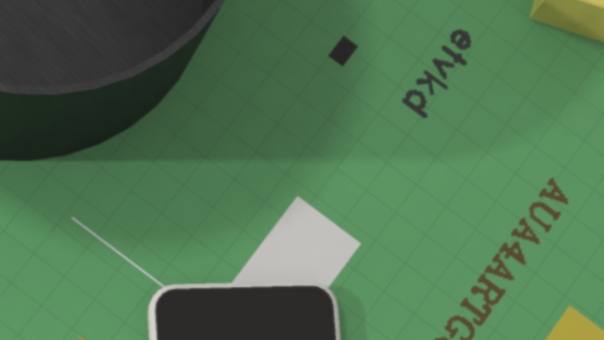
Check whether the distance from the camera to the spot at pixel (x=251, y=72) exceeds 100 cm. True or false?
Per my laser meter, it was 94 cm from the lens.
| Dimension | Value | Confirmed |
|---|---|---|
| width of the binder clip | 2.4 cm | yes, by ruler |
False.
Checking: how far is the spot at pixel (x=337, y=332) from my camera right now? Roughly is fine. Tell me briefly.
The spot at pixel (x=337, y=332) is at a depth of 91 cm.
